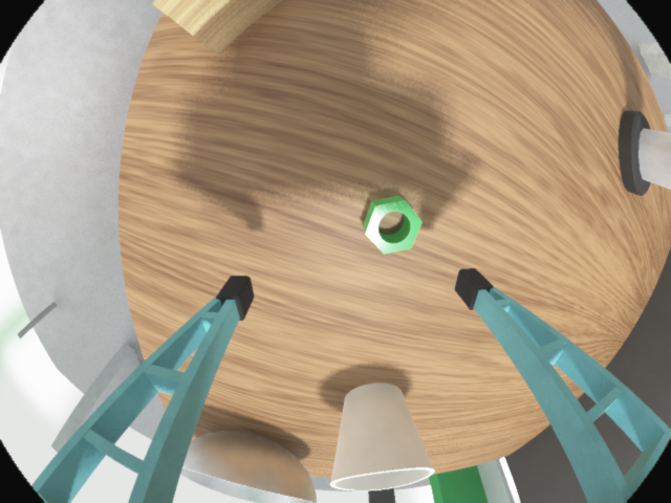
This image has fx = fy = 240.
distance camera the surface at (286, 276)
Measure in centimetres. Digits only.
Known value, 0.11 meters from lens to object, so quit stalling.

11

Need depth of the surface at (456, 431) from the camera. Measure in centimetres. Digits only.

18.8

